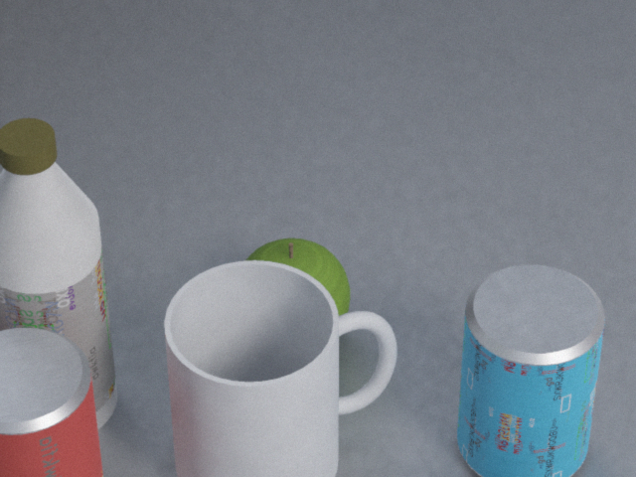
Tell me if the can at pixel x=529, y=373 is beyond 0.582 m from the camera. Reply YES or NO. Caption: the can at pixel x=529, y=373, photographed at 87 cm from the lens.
YES.
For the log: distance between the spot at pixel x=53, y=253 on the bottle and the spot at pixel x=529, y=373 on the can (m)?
0.207
